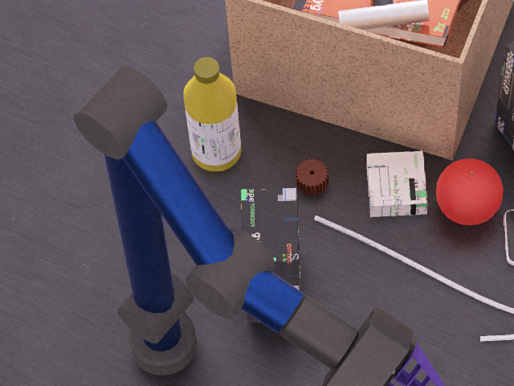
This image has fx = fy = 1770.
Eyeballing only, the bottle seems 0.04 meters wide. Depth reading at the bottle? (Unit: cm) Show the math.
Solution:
Actual size: about 6.2 cm
Opposite edges: (186, 117), (236, 111)
Size in the image = sqrt((236 - 186)^2 + (117 - 111)^2) = 50 px
Distance = focal length * actual size / size in the image = 1770 * 6.2 / 50 = 219.5 cm
